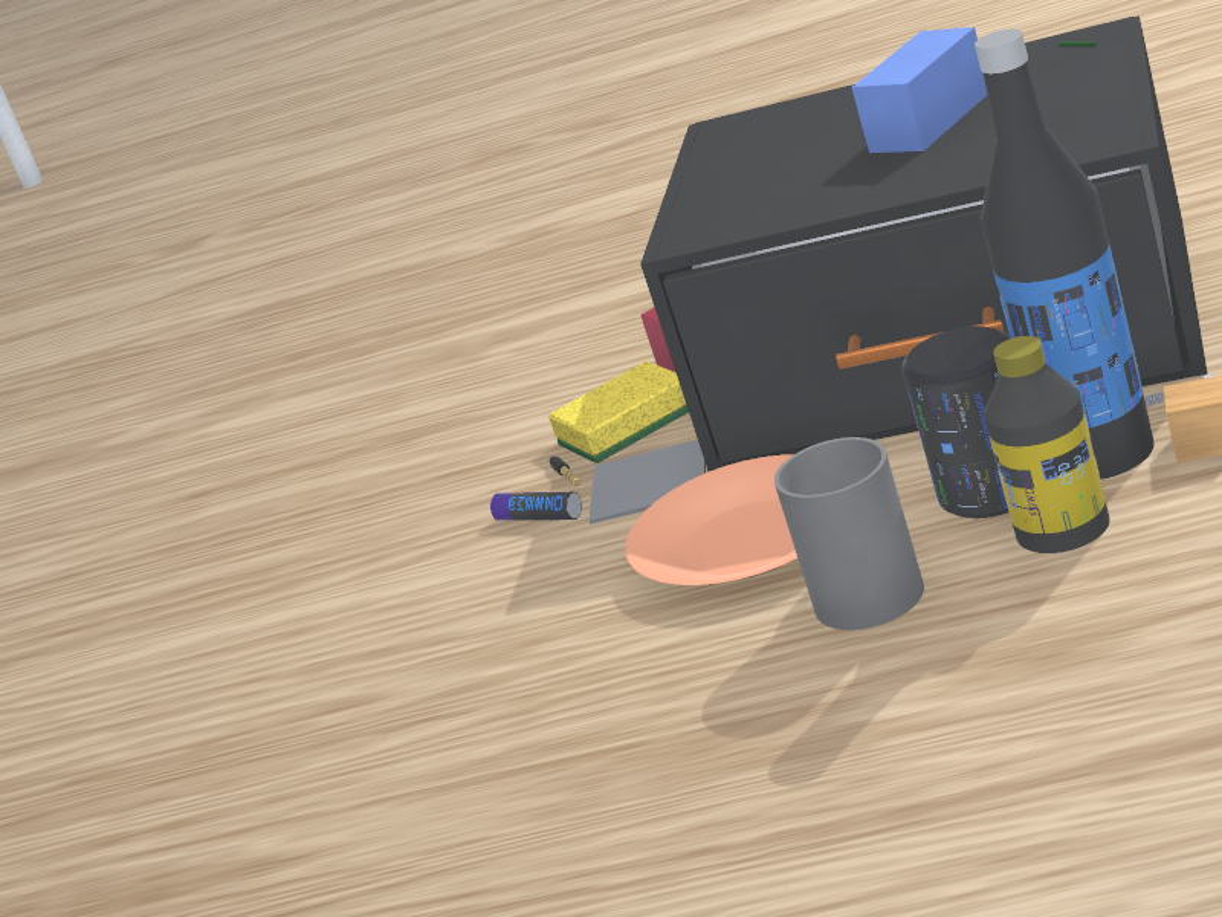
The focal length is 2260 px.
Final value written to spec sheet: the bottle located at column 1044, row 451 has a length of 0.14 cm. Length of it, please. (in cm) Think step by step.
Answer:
0.14 cm can't be right, so I'll go by the picture.
Distance from the camera ≈ 142.3 cm
Edge pixels: (1015, 337), (1068, 549)
Apparent span = √((1068 - 1015)² + (549 - 337)²) = 219 px
Physical span = distance from the camera × apparent span / focal length = 142.3 × 219 / 2260 = 13.8 cm
